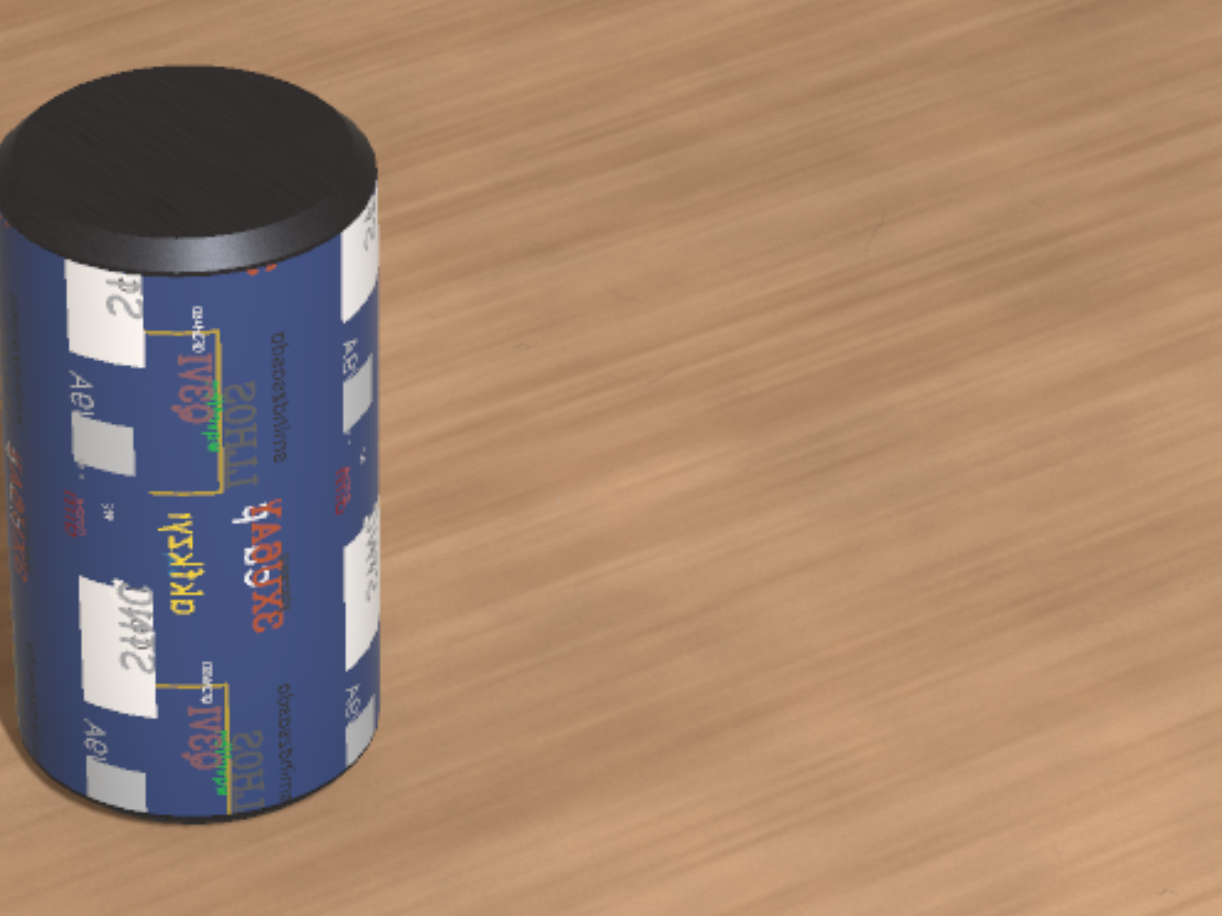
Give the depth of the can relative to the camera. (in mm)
I'd say 930 mm.
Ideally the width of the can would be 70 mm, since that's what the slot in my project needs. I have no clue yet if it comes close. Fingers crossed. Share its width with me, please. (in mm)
The can: about 65 mm.
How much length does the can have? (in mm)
134 mm.
